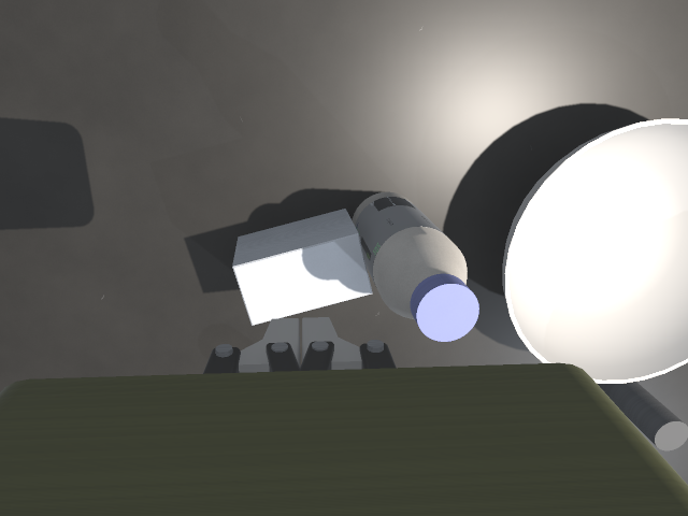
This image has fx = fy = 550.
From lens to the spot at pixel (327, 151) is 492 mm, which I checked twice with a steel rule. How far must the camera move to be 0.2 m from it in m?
Going by the figure you gave, it's 0.292 m.

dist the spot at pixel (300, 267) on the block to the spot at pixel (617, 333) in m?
I get 0.336 m.

